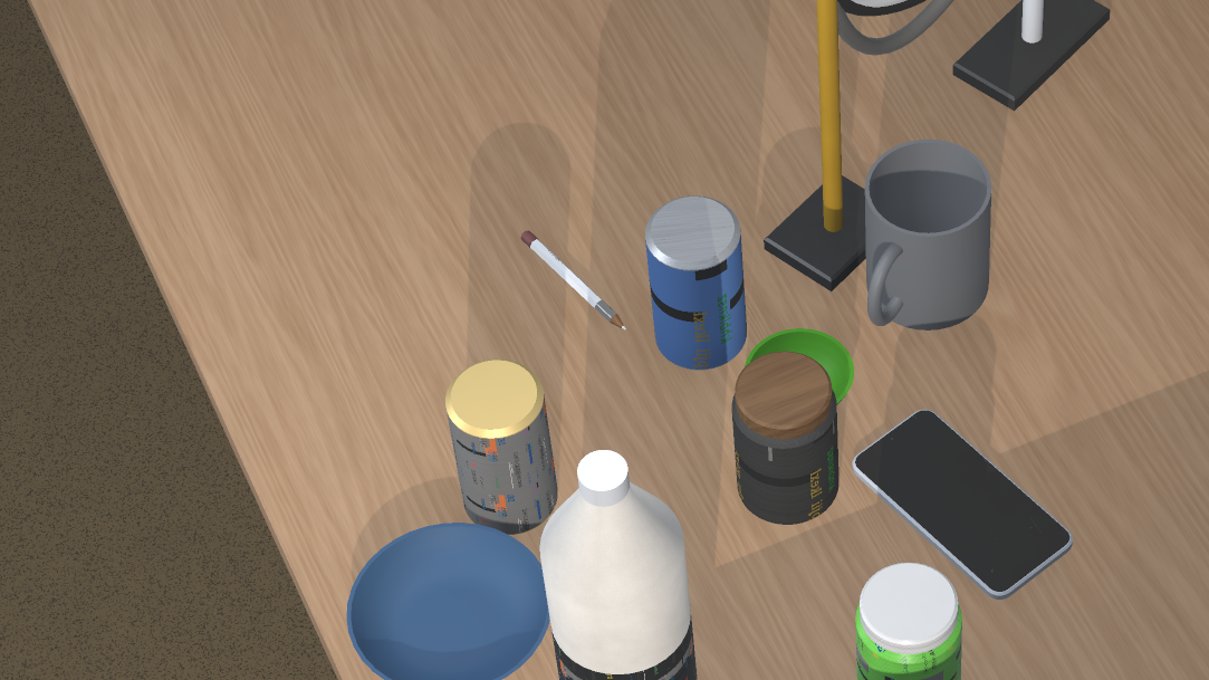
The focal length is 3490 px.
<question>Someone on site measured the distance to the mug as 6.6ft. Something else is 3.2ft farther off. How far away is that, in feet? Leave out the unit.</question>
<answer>9.8</answer>
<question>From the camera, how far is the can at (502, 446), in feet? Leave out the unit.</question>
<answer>6.3</answer>
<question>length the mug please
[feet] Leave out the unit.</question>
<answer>0.4</answer>
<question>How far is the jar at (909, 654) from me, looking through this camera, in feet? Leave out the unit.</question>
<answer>6</answer>
